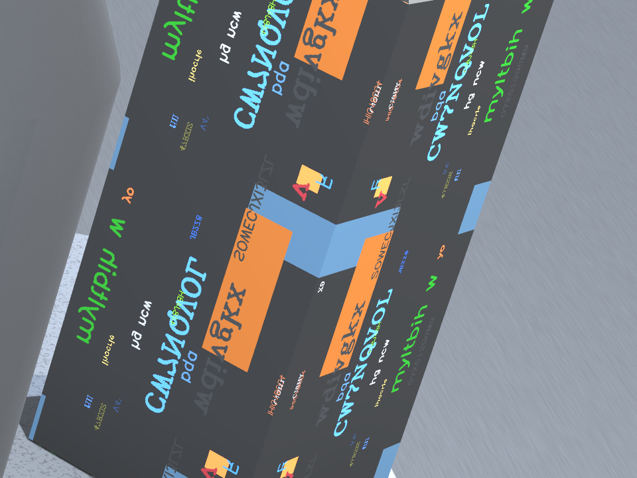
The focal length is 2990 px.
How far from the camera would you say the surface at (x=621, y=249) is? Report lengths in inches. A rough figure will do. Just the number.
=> 152
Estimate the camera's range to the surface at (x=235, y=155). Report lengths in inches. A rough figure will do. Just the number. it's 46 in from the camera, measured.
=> 46
